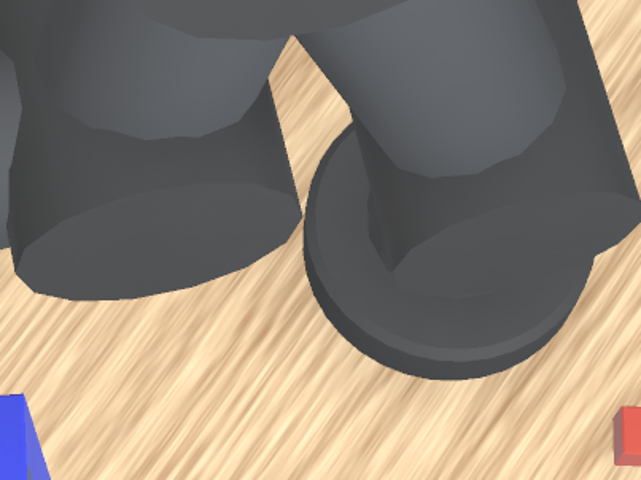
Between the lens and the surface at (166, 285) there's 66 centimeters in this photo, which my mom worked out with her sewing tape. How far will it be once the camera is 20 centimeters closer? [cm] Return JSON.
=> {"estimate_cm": 46}
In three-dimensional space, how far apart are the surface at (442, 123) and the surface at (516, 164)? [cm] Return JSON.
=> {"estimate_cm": 5.6}
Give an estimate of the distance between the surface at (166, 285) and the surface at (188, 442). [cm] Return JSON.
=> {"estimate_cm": 17.3}
